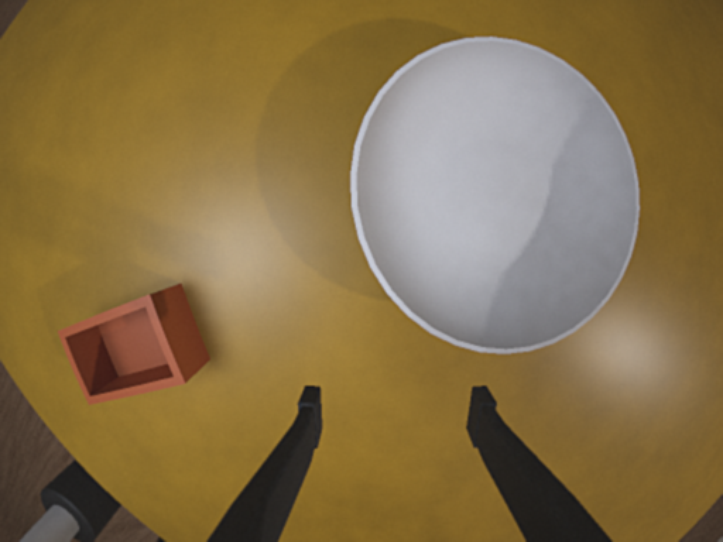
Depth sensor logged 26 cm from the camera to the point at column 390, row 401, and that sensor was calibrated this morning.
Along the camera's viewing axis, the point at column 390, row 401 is 26 cm out.
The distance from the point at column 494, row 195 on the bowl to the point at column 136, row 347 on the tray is 30 cm.
